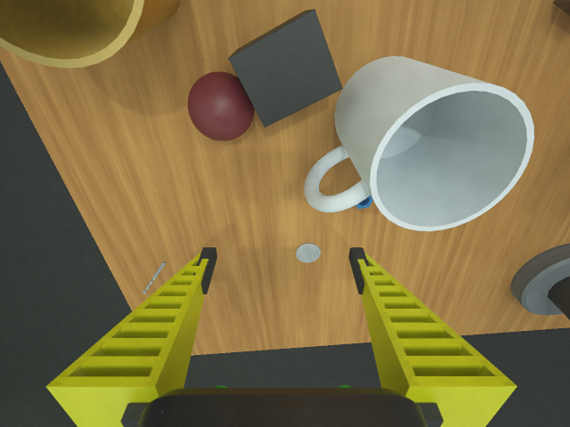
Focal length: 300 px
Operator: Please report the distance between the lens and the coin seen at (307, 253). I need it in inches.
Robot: 11.6
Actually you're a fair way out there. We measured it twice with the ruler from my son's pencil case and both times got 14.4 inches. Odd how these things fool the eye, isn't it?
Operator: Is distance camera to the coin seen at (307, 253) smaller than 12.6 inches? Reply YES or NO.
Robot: NO.
